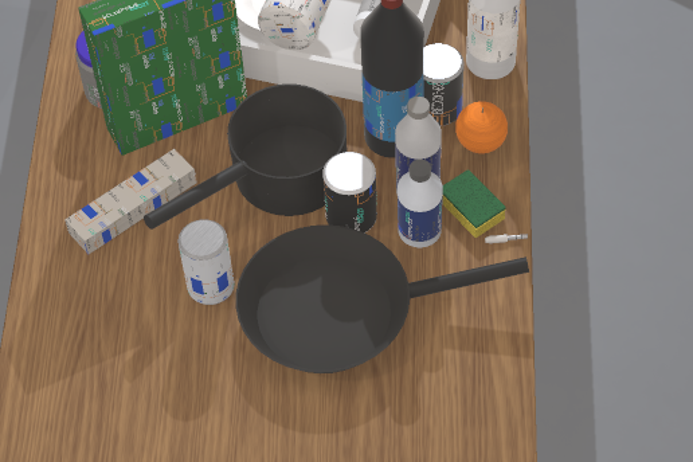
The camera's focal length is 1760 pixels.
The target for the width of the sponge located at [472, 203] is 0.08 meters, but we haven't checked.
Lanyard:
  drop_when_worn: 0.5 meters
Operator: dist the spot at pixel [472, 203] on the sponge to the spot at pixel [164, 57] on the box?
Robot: Just about 0.48 meters.
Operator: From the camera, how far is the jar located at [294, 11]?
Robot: Roughly 2.58 meters.
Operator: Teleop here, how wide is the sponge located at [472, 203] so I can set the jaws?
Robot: My estimate is 0.06 meters.
